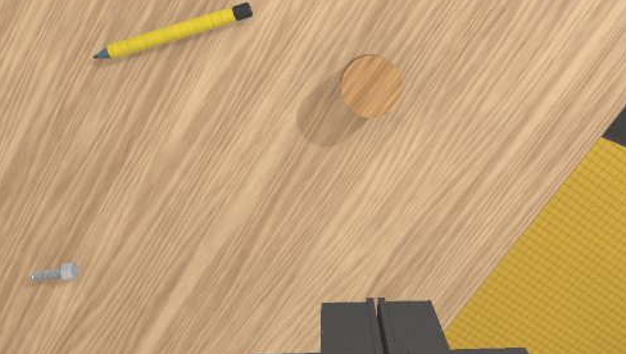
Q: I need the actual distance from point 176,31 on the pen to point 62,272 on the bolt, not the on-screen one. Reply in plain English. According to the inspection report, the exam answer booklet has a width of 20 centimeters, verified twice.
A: roughly 21 centimeters
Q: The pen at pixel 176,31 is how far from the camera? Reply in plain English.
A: 36 centimeters or so.
